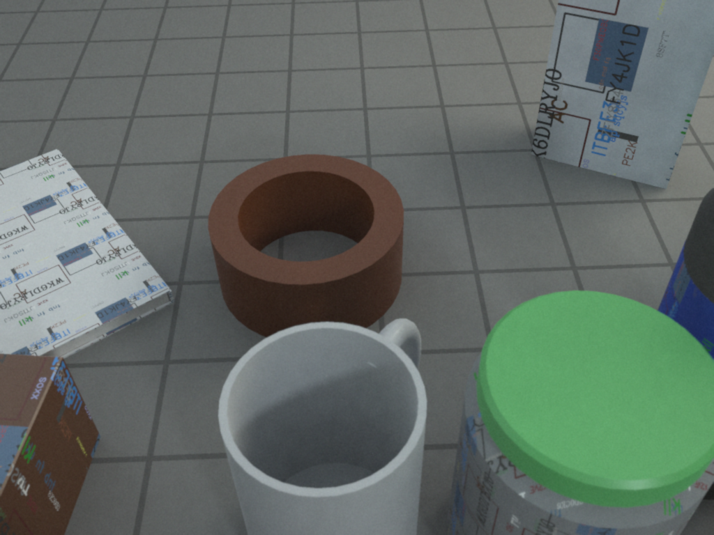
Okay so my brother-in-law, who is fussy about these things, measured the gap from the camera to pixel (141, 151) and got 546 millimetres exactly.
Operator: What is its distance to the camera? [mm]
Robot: 546
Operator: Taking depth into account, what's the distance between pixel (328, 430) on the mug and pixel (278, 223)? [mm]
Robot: 167
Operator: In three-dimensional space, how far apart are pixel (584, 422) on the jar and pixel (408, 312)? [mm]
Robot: 200
